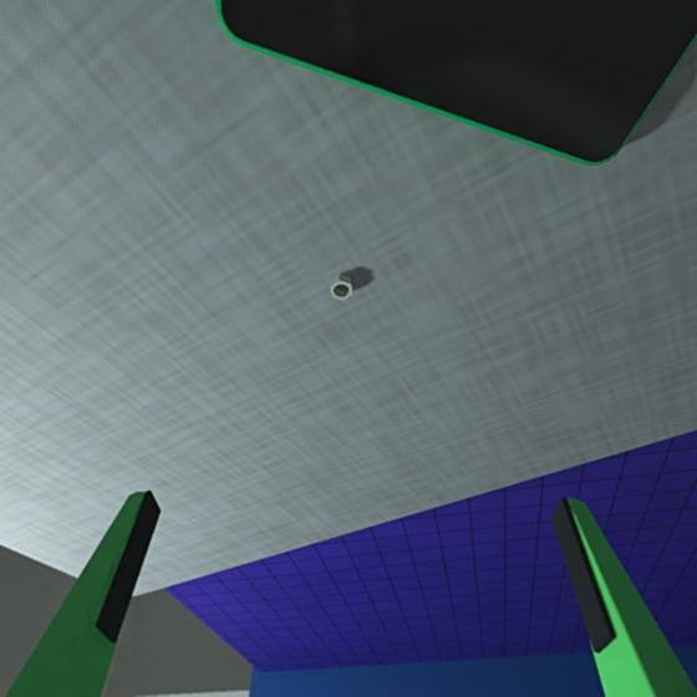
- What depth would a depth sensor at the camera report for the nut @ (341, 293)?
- 21.5 cm
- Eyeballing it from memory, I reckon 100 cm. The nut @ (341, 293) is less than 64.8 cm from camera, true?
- yes
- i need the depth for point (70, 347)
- 24.1 cm
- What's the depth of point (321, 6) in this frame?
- 14 cm
